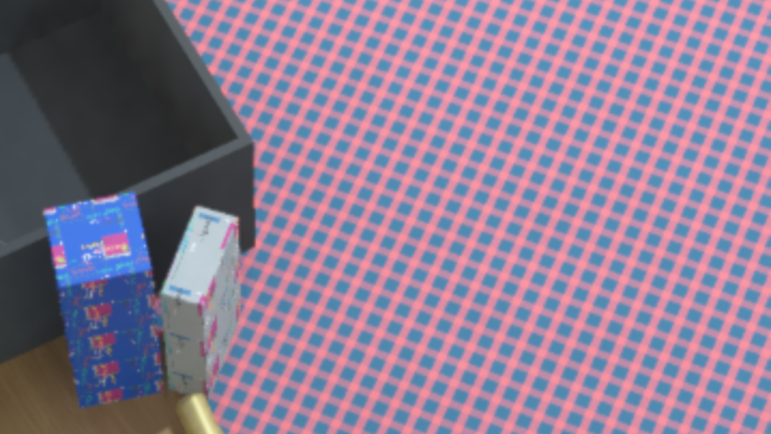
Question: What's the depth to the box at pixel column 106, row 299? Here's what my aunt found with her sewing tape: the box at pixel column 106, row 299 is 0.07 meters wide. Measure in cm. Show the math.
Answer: Physical size ≈ 7.0 cm, as given
Opposite edges: (60, 308), (153, 292)
Apparent size = √((153 − 60)² + (308 − 292)²) = 94 px
Focal length ≈ 2310 px
Distance = focal length × physical size ÷ apparent size = 2310 × 7.0 ÷ 94 = 172.0 cm
